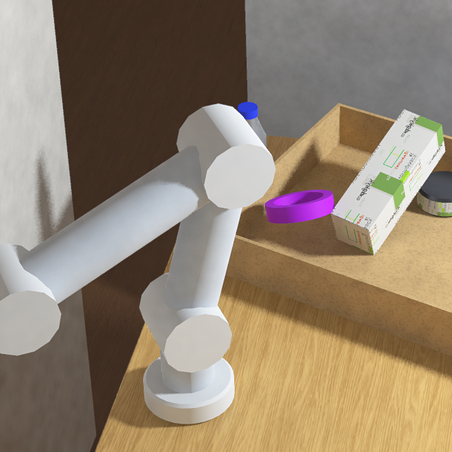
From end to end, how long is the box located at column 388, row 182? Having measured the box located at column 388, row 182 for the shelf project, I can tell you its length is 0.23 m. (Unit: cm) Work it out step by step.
Actual size = 23.0 cm, as given
No estimate is needed, so the answer is 23.0 cm.
